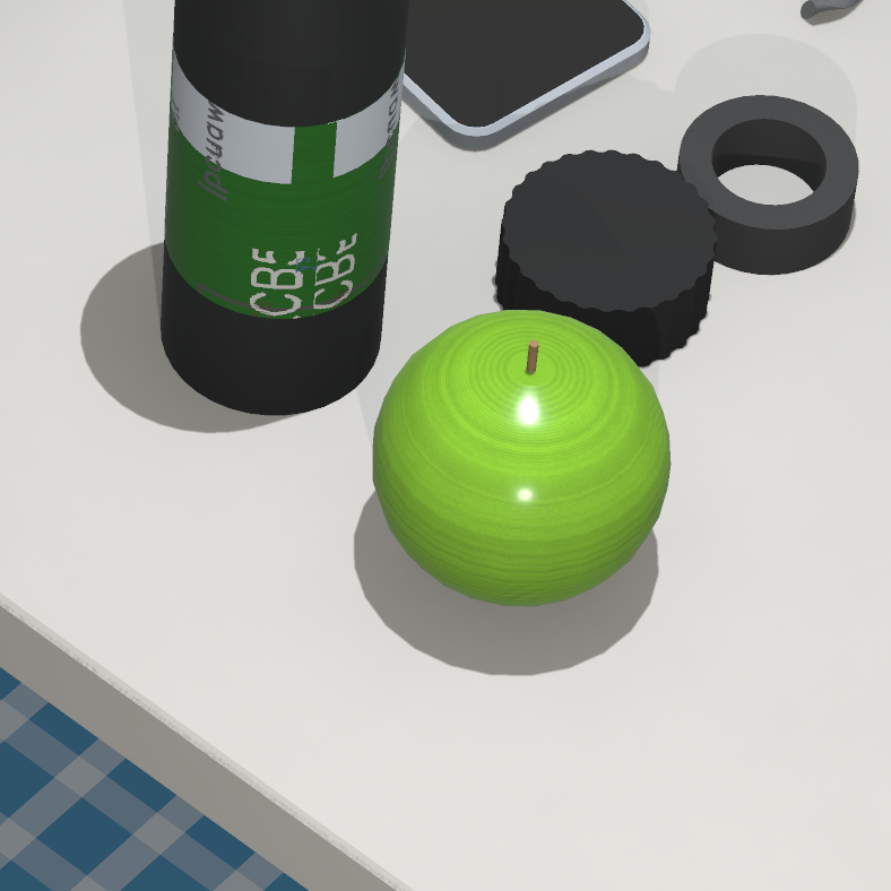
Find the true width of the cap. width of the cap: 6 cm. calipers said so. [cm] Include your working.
Actual size ~ 6.0 cm (as stated)
Answer: 6.0 cm
